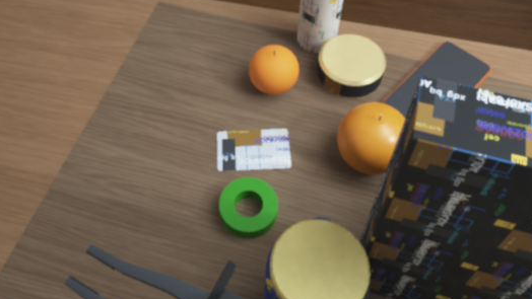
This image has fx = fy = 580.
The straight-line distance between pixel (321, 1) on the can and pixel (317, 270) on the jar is 34.1 cm.
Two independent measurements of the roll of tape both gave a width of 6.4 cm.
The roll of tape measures 6.4 cm across.
